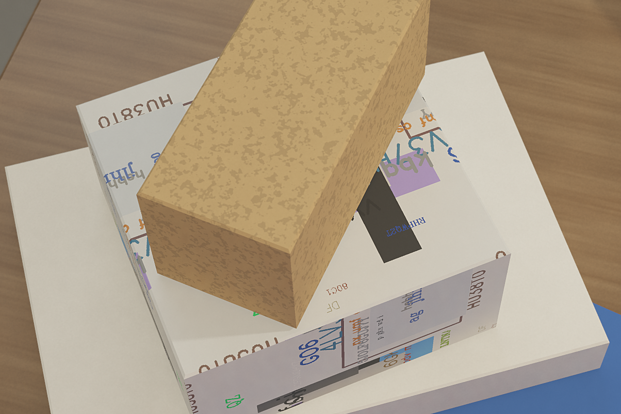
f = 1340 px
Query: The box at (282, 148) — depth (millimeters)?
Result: 366 mm
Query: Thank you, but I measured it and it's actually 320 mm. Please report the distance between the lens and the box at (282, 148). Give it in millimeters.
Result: 320 mm
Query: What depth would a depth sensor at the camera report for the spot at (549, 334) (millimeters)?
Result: 388 mm
